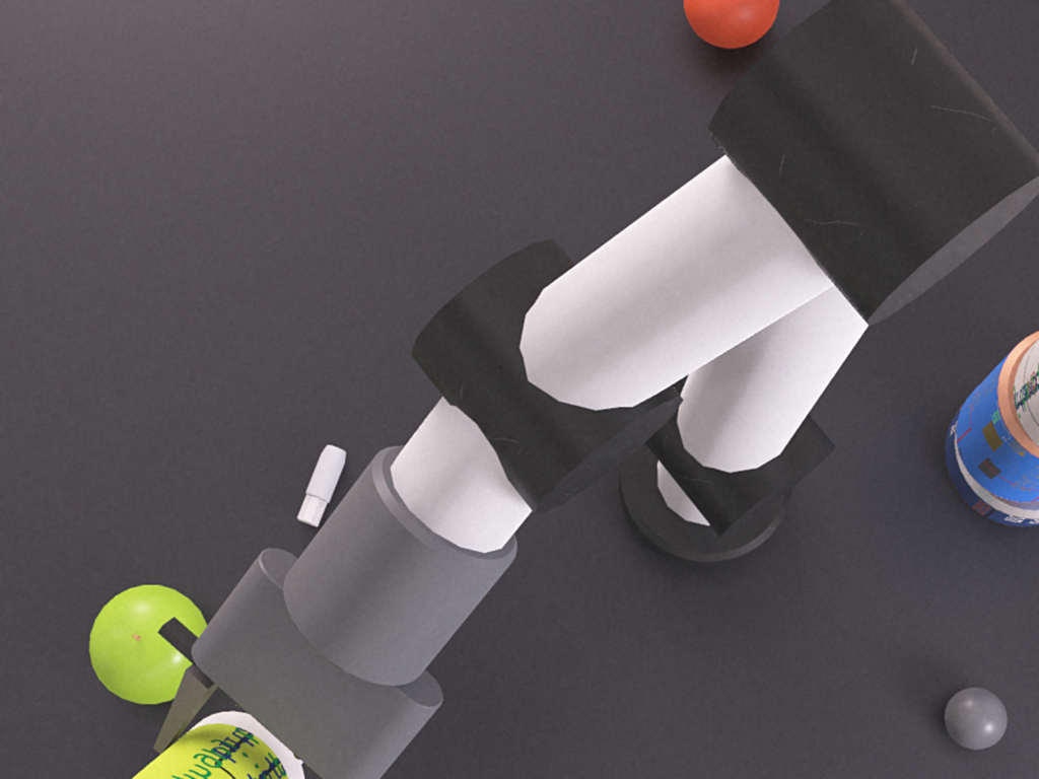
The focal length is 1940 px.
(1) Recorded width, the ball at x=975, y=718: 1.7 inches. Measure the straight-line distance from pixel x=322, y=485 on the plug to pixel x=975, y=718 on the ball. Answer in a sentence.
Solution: I get 19.7 inches.
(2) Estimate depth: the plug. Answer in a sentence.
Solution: The camera is 56.8 inches from the plug.
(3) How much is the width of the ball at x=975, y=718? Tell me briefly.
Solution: 1.7 inches wide.
